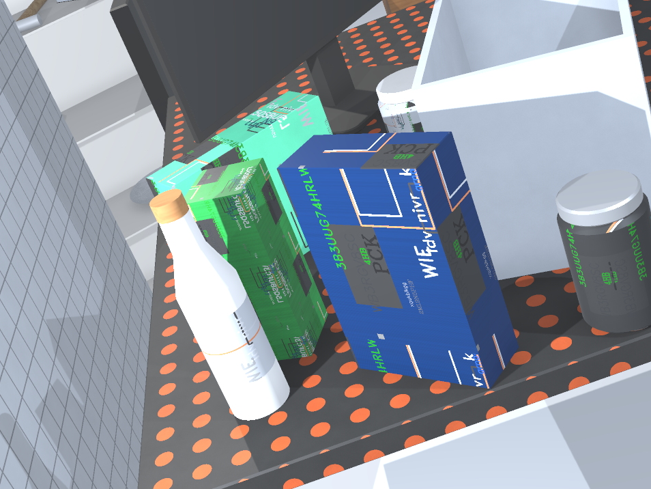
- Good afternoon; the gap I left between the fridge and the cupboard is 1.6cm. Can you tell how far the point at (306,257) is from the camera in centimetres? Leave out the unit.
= 120.4
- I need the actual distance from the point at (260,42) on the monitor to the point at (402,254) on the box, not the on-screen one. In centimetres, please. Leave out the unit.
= 65.7
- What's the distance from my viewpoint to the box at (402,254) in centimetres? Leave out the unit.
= 85.1
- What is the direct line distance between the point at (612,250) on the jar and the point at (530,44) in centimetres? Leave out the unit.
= 42.4
